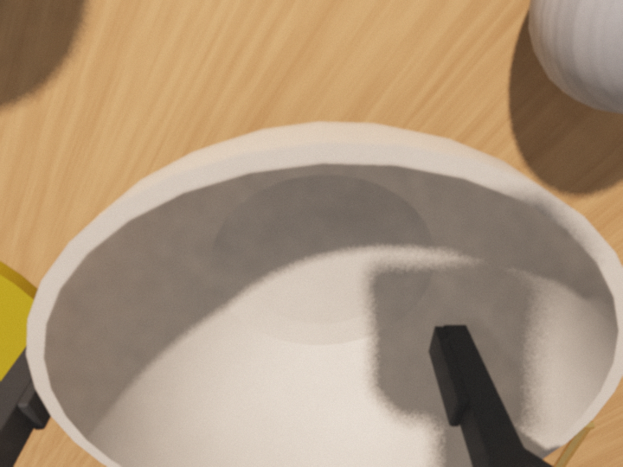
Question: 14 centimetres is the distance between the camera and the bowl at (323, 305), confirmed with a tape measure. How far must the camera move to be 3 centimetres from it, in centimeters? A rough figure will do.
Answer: It works out to 11 centimetres.

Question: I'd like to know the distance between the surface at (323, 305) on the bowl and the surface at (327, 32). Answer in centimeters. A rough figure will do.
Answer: In the real scene, the surface at (323, 305) on the bowl and the surface at (327, 32) are separated by 8 centimetres, point to point.

